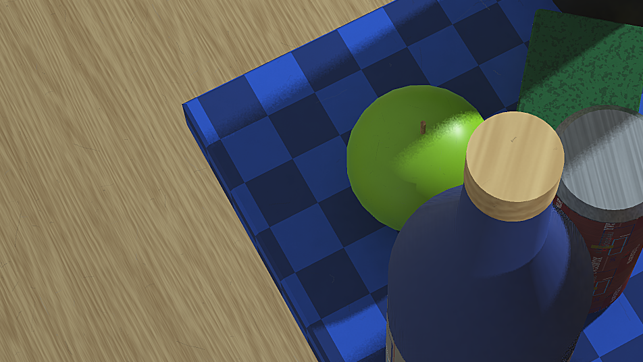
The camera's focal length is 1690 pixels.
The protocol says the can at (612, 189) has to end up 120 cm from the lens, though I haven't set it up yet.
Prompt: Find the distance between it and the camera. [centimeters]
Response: 68.7

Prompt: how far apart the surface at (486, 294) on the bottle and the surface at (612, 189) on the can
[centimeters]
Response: 13.3

